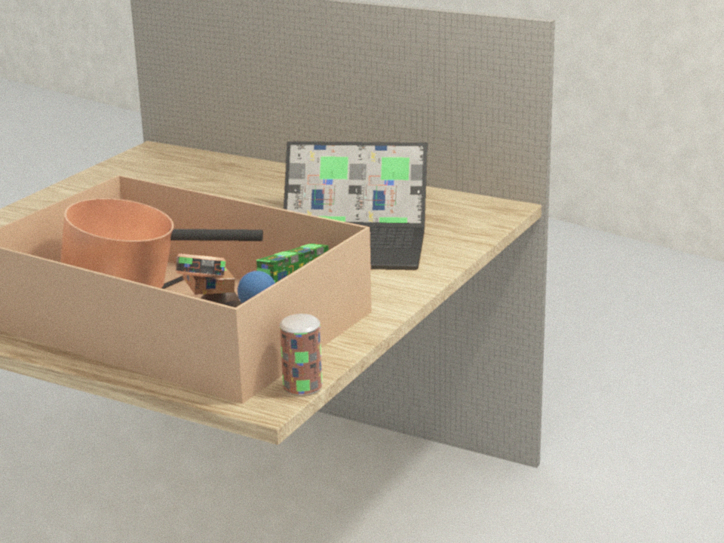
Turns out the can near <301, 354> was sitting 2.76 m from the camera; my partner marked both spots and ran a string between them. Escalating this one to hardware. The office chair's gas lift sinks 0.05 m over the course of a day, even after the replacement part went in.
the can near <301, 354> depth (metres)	2.76
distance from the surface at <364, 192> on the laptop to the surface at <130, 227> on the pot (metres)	0.69
